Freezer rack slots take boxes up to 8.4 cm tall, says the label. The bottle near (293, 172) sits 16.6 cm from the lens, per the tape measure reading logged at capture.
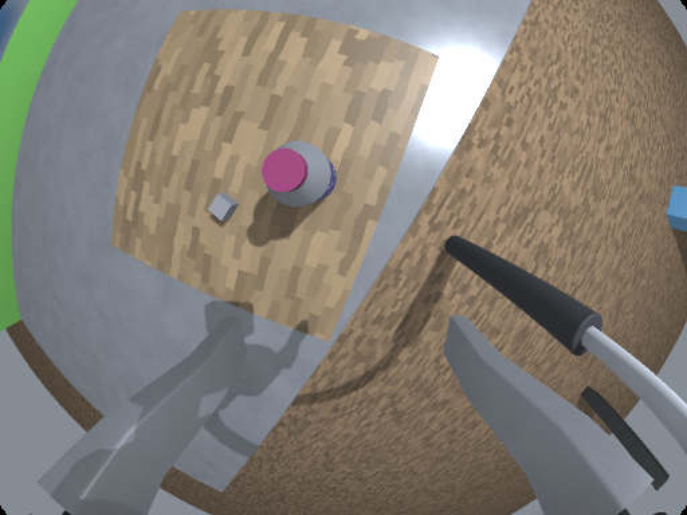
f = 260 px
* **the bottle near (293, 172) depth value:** 16.6 cm
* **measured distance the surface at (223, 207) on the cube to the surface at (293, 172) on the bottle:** 16.2 cm
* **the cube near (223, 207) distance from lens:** 28.6 cm
